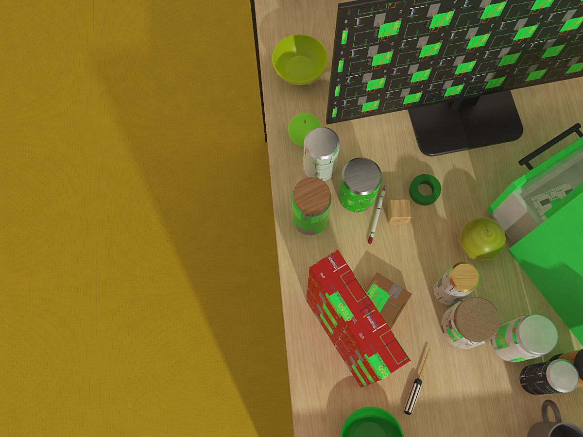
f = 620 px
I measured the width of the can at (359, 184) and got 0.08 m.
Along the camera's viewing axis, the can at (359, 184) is 1.28 m out.
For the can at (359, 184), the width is 0.08 m.
